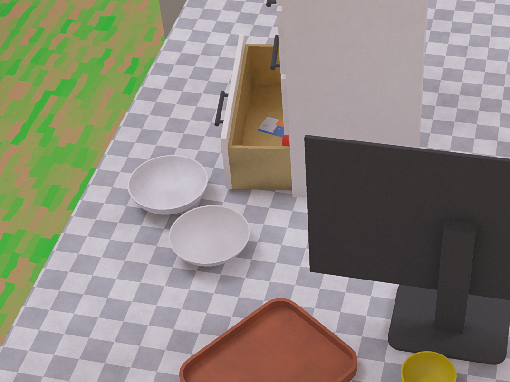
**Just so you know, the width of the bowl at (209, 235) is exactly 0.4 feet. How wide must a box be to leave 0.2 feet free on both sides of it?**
0.8 feet

